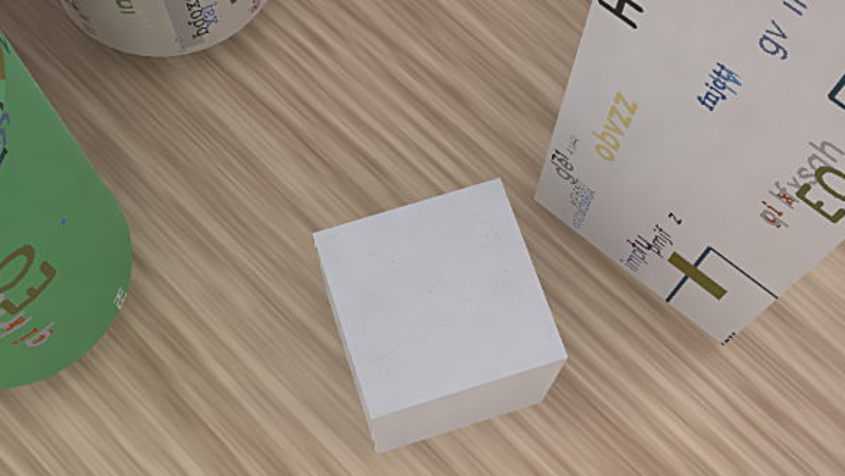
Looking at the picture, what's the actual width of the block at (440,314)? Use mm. 46
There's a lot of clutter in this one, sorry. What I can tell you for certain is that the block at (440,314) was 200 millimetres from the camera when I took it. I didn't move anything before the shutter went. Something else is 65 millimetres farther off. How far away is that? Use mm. 265
